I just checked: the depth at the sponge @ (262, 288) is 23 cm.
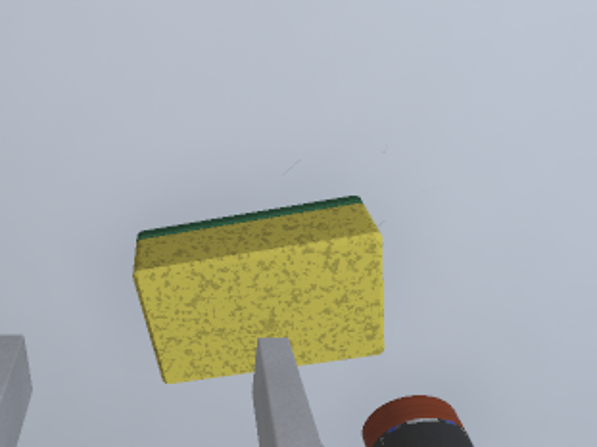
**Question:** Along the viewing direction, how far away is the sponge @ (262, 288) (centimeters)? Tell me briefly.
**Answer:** The camera is 23 cm from the sponge @ (262, 288).

